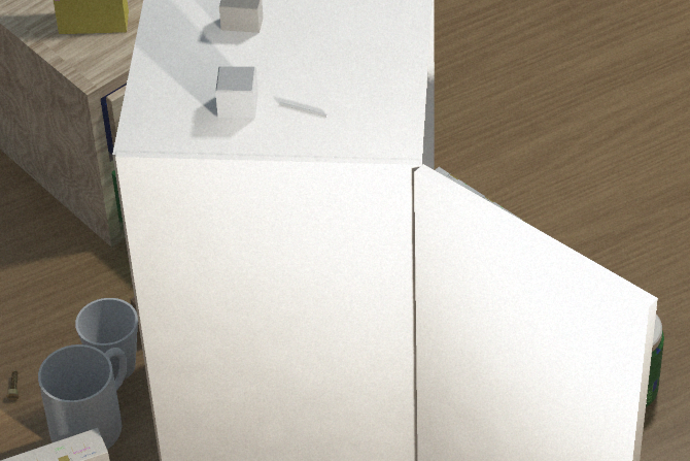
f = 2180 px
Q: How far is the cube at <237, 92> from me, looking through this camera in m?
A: 2.17 meters
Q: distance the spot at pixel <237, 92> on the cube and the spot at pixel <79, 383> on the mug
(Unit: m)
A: 0.69 meters
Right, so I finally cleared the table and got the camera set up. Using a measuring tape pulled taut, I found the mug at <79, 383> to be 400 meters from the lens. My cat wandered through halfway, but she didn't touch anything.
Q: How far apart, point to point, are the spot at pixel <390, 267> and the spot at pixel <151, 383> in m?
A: 0.34 meters
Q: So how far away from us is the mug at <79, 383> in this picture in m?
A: Roughly 2.73 meters. The 400 meters figure must have the wrong number or unit.
